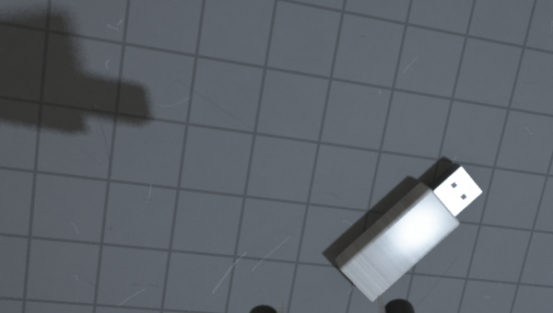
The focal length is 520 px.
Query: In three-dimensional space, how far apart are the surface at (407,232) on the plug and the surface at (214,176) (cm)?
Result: The segment joining the surface at (407,232) on the plug and the surface at (214,176) has a length of 6.2 centimetres.
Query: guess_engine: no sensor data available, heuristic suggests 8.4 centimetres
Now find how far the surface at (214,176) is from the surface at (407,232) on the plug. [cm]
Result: Measured point to point, the surface at (407,232) on the plug and the surface at (214,176) are 6.2 centimetres apart.
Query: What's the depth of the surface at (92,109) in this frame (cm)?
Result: The range from the camera to the surface at (92,109) is 15 centimetres.
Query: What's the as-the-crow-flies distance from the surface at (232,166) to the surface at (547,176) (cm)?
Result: The distance from the surface at (232,166) to the surface at (547,176) is 10.5 centimetres.
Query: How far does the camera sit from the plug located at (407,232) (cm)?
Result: The range from the camera to the plug located at (407,232) is 15.9 centimetres.
